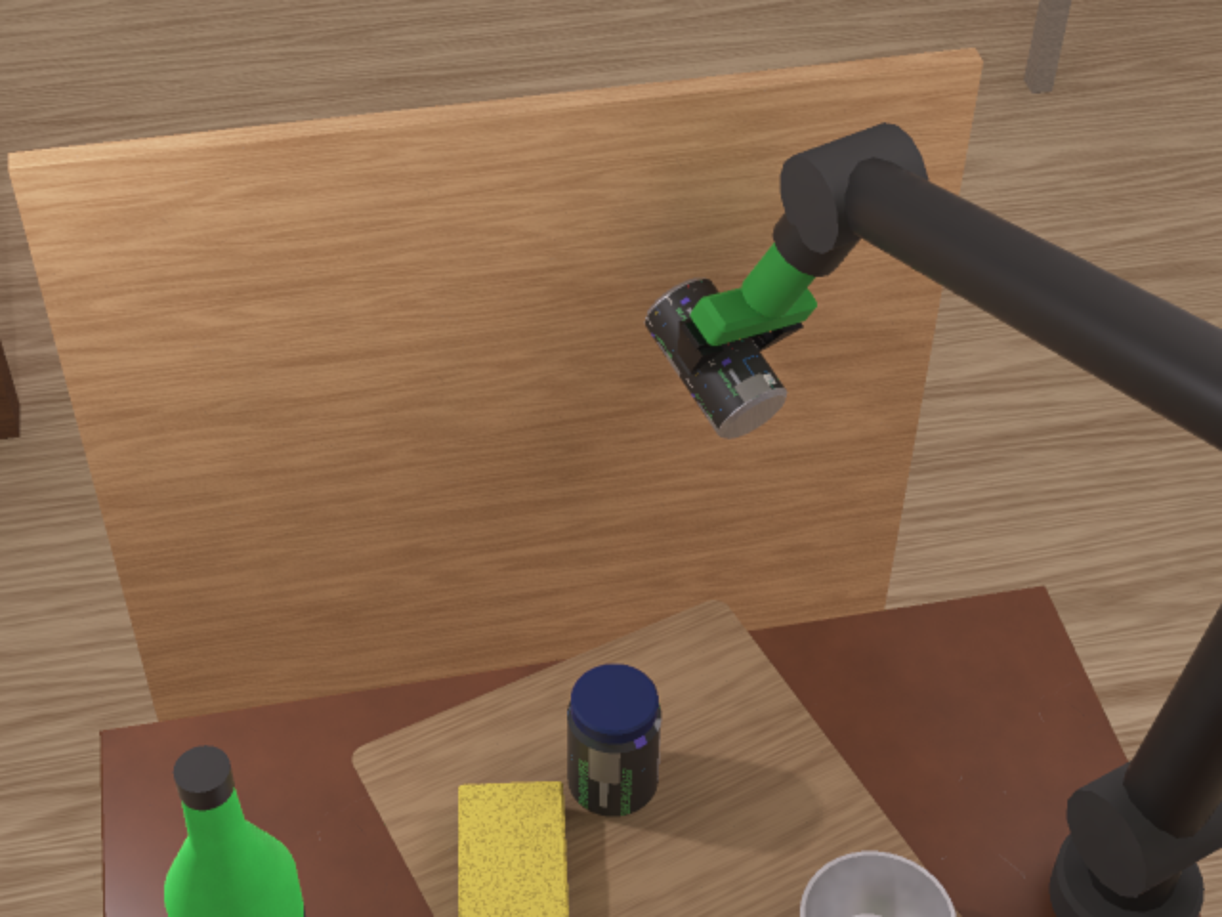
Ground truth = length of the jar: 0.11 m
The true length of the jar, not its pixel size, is 0.11 m.
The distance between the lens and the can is 1.47 m.
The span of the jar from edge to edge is 0.06 m.
